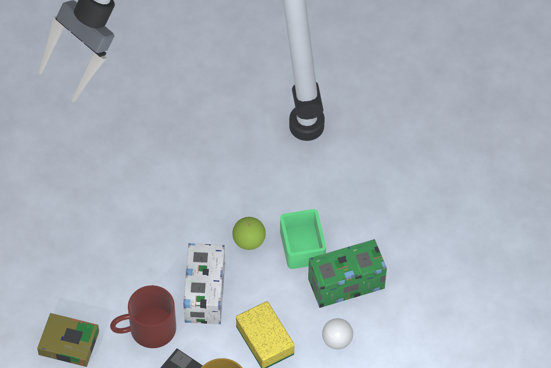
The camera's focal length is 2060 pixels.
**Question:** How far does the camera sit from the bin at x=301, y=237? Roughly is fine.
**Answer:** ~3.9 meters

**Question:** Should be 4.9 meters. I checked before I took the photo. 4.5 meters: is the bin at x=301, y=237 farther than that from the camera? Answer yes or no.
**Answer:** yes

